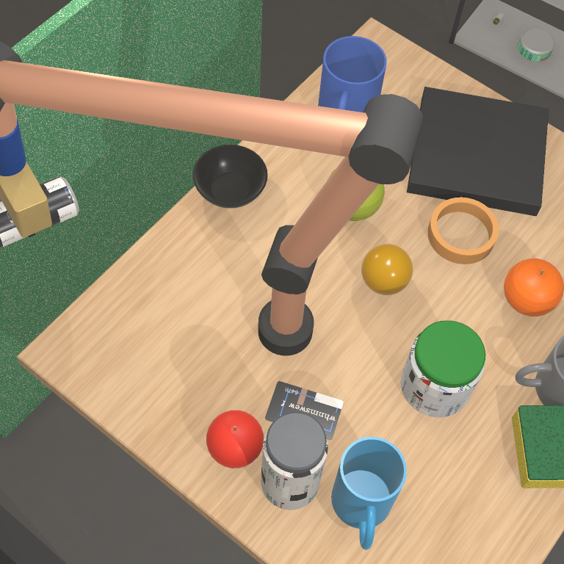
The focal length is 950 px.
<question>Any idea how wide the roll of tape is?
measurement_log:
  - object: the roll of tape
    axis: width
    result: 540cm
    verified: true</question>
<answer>About 9.1cm, going by the photo. Is 540cm a typo?</answer>
